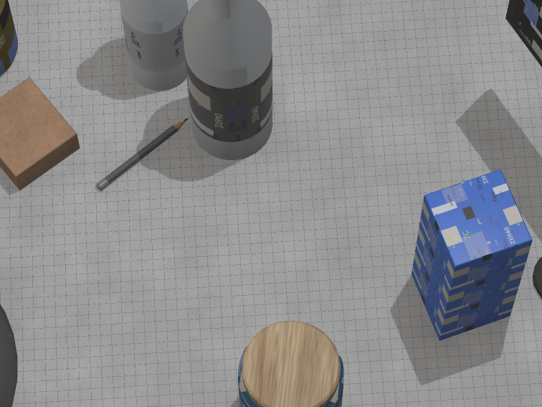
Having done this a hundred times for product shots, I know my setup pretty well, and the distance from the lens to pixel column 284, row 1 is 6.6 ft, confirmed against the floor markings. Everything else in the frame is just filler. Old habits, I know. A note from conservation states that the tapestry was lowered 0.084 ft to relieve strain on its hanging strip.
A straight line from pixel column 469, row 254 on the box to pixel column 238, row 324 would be 0.9 ft long.
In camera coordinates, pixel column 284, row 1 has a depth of 6.6 ft.
